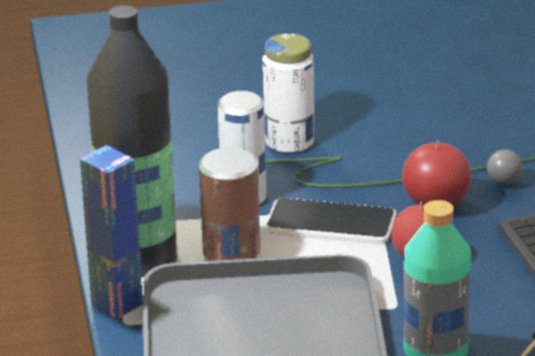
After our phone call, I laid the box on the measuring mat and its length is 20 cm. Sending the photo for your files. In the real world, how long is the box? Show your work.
Actual span ≈ 20.0 cm (your figure)
There's nothing to calculate: the length is 20.0 cm.
